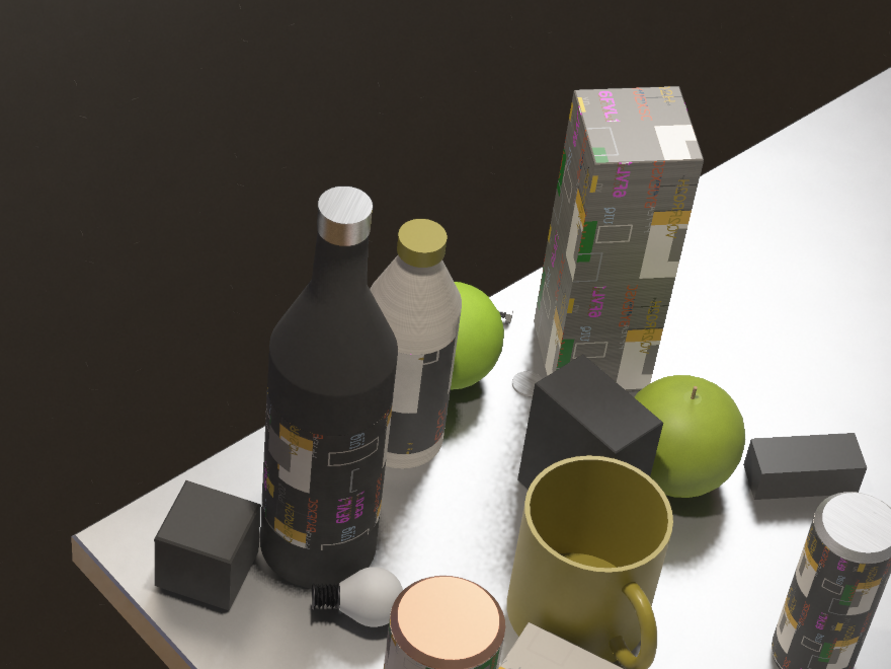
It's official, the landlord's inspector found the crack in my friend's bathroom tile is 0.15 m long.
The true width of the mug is 0.09 m.
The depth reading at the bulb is 1.39 m.
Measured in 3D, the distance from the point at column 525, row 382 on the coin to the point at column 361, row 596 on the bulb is 0.24 m.
